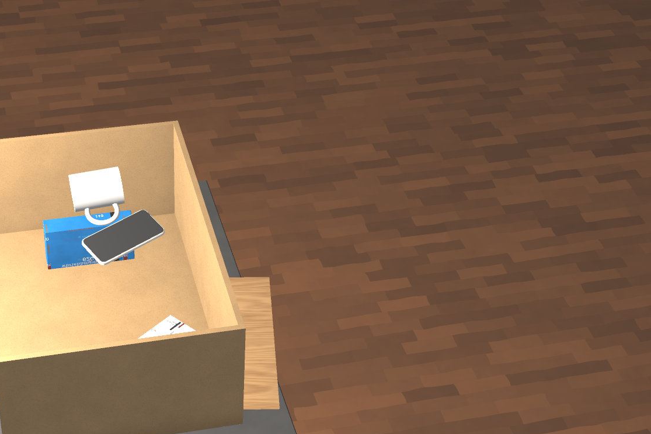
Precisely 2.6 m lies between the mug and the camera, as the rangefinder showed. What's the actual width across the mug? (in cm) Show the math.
Distance = 260.0 cm (from the question)
Opposite edges: (73, 202), (123, 193)
Apparent span = √((123 - 73)² + (202 - 193)²) = 51 px
Focal length ≈ 1410 px
True span = distance · apparent span / focal length = 260.0 · 51 / 1410 = 9.4 cm
